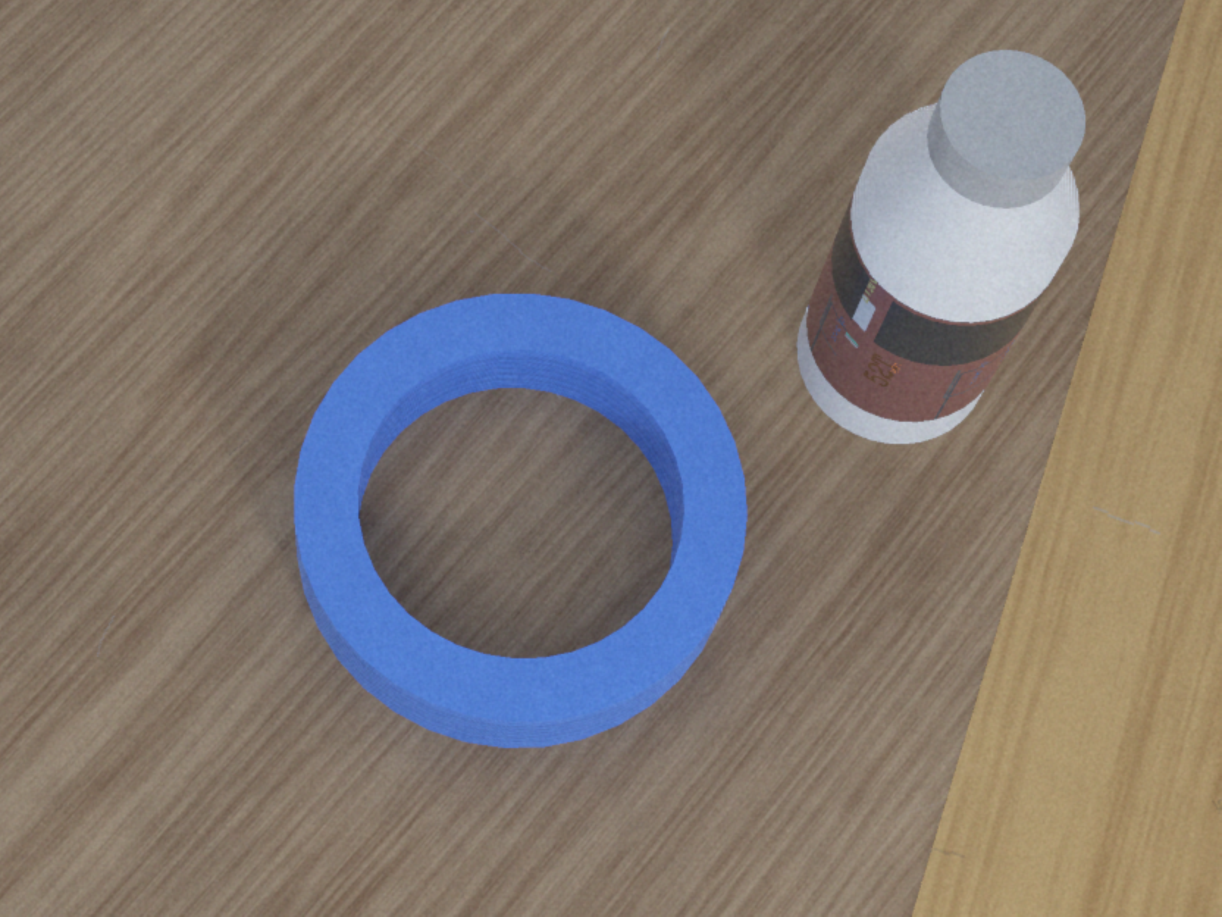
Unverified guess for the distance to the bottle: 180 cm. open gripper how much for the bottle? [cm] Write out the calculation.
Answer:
Depth: about 55.4 cm
Endpoints: (855, 191), (1039, 299)
Size in pixels = sqrt((1039 - 855)^2 + (299 - 191)^2) = 213 px
Focal length: about 2540 px
Real size = depth * size in pixels / focal length = 55.4 * 213 / 2540 = 4.6 cm
